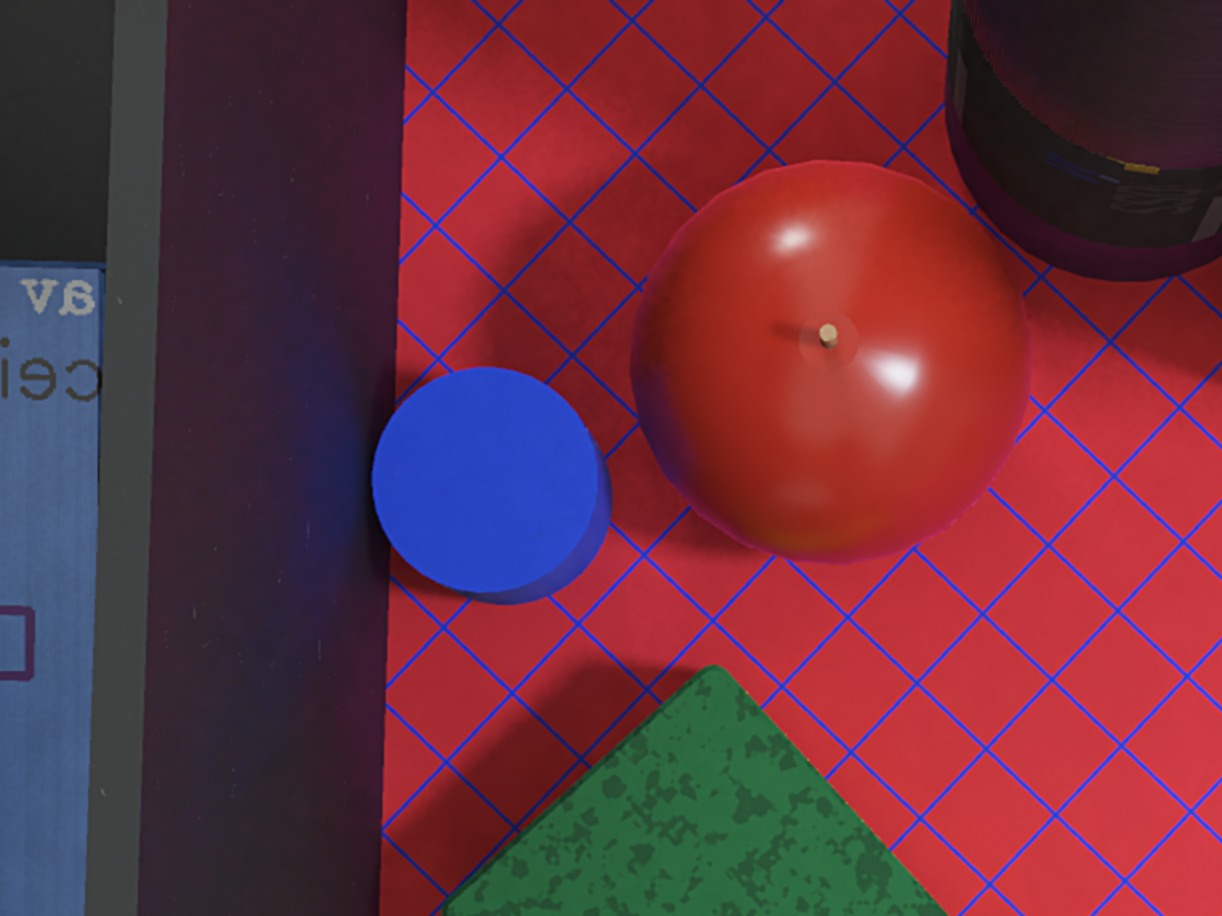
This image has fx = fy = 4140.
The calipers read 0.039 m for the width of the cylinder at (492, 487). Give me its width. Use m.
0.039 m
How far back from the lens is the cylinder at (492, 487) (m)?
0.64 m
